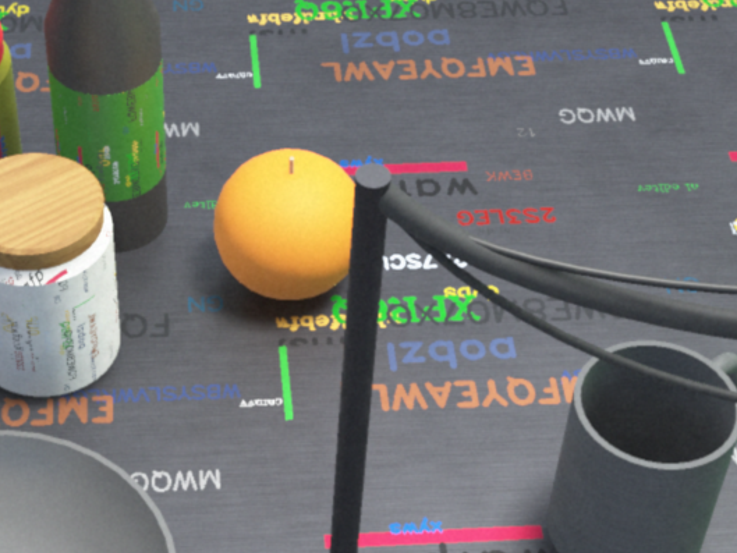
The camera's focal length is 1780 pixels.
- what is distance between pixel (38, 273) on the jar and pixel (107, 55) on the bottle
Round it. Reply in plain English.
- ~12 cm
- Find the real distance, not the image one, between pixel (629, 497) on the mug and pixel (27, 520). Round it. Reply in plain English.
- I get 29 cm.
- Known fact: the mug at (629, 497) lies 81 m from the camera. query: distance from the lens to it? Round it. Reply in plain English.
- Roughly 81 cm. The 81 m figure must have the wrong number or unit.
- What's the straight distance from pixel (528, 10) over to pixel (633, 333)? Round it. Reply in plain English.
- Just about 28 cm.
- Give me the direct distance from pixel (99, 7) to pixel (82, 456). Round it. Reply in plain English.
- Just about 22 cm.
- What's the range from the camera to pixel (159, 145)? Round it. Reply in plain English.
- 96 cm.
